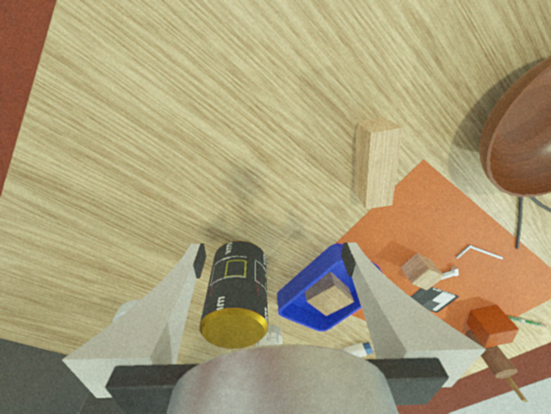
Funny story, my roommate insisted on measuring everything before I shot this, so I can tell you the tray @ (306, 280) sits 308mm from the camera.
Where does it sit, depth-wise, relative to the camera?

308mm.

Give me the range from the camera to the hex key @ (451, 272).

338mm.

